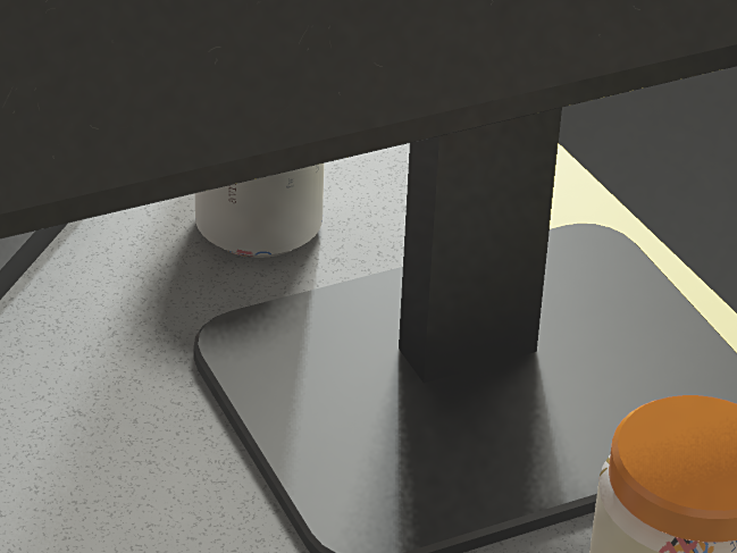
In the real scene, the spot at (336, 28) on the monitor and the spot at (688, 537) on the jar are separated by 22 centimeters, point to point.
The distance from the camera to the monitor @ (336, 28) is 79.4 centimeters.
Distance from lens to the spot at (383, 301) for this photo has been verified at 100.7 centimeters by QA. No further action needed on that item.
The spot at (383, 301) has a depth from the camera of 100.7 centimeters.
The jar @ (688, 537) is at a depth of 78 centimeters.
